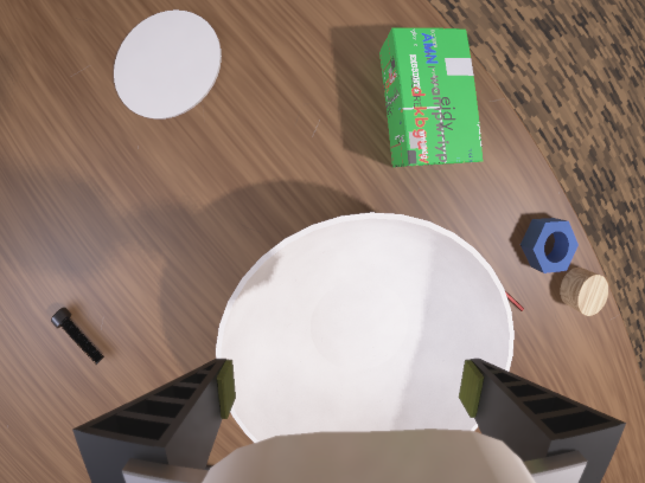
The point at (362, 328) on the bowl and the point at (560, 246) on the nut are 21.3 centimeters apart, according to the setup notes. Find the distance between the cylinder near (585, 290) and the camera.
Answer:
~31.6 centimeters.
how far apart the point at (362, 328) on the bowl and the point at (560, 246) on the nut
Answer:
21.3 centimeters.
